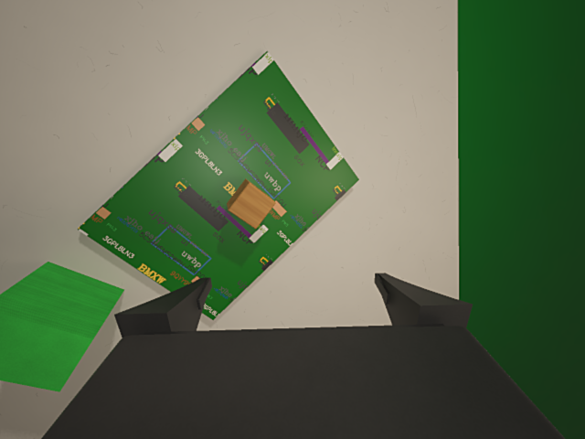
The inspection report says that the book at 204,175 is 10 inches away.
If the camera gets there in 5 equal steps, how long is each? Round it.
2 inches

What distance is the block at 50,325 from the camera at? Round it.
Approximately 8 inches

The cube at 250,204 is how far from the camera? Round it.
Approximately 10 inches

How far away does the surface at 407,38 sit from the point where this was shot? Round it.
Approximately 11 inches

